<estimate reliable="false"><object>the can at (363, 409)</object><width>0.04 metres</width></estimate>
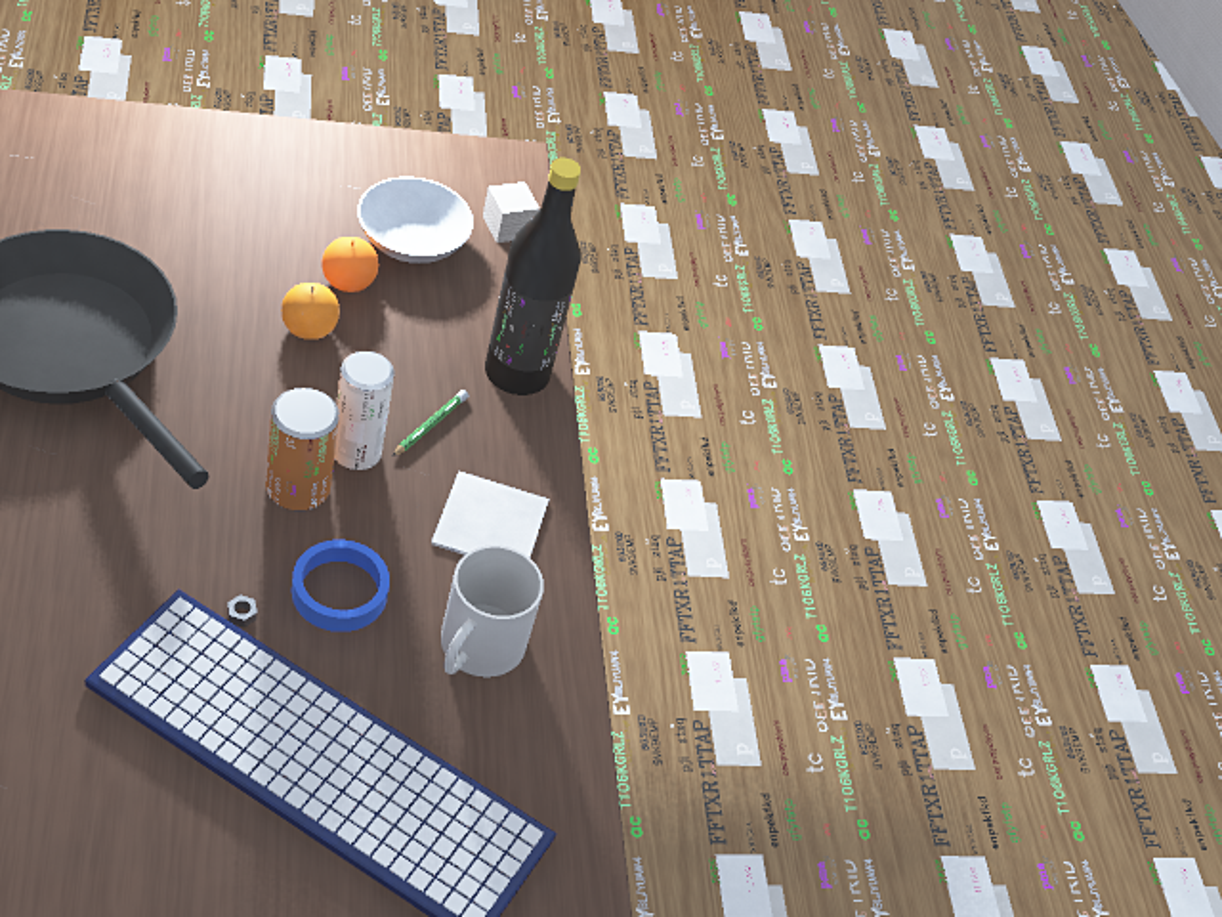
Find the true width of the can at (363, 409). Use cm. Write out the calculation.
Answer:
Depth ≈ 169.0 cm
Opposite edges: (338, 407), (387, 413)
Span in pixels = √((387 − 338)² + (413 − 407)²) = 49 px
Focal length ≈ 1670 px
True span = depth × span in pixels / focal length = 169.0 × 49 / 1670 = 5.0 cm
